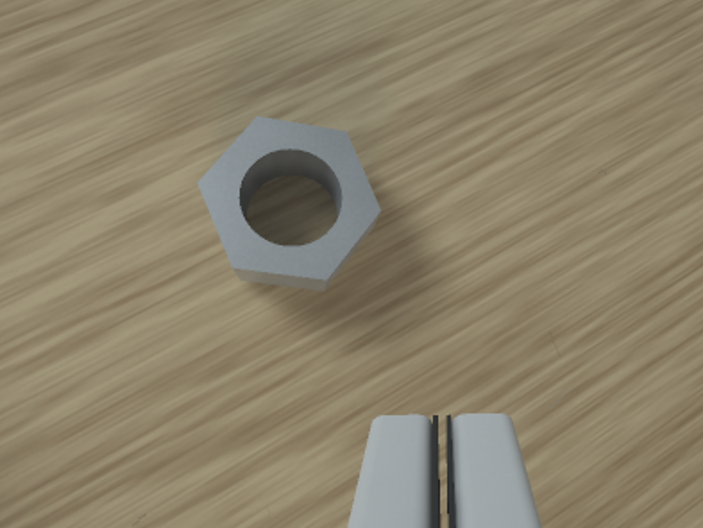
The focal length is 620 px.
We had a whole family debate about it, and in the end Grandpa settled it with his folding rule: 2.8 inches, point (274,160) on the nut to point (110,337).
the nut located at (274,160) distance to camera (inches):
7.4
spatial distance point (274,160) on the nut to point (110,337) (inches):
2.8
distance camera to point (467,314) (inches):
7.9
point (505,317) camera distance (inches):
7.9
